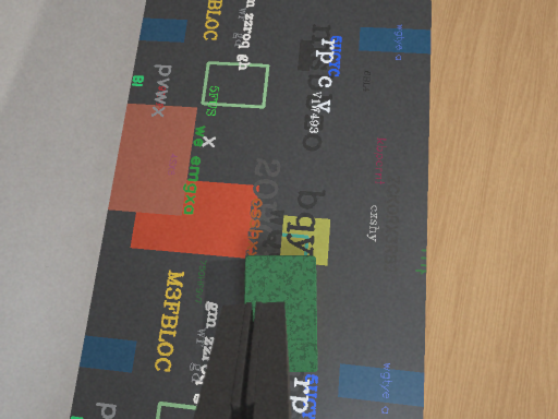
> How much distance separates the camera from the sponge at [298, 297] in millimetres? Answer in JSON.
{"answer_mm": 359}
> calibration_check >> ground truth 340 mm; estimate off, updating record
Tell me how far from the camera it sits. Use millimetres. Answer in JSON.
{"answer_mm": 340}
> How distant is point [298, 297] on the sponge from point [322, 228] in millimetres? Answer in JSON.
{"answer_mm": 78}
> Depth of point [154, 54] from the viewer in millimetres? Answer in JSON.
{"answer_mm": 437}
